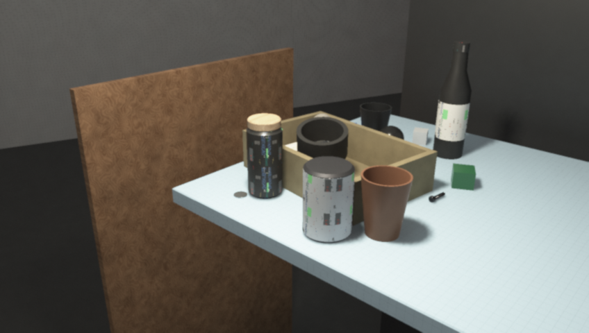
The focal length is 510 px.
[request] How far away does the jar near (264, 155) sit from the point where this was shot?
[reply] 0.835 m
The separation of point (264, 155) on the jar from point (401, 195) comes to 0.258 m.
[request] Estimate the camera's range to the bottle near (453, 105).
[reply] 1.076 m
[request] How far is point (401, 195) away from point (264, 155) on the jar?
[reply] 0.258 m
